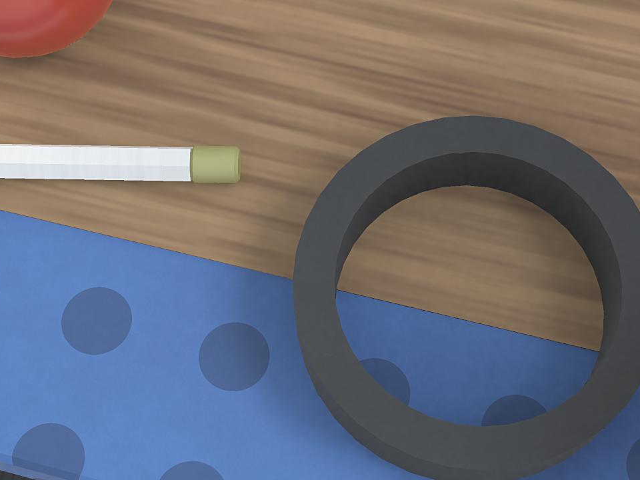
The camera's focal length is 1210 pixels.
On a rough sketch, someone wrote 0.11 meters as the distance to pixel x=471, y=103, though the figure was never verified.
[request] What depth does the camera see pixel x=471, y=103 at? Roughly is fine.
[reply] About 0.36 meters.
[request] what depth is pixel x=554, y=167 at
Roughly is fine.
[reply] About 0.33 meters.
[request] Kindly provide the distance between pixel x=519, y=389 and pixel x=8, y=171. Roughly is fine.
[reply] About 0.16 meters.
